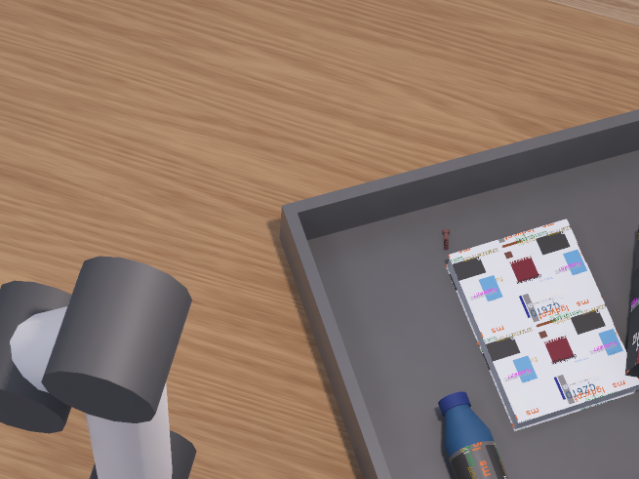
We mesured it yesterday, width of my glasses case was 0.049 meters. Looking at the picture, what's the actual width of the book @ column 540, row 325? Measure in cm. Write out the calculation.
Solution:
Distance ≈ 180.3 cm
Opposite edges: (480, 349), (602, 298)
Size in the image = √((602 − 480)² + (349 − 298)²) = 132 px
Focal length ≈ 1780 px
Physical size = distance × size in the image ÷ focal length = 180.3 × 132 ÷ 1780 = 13.4 cm
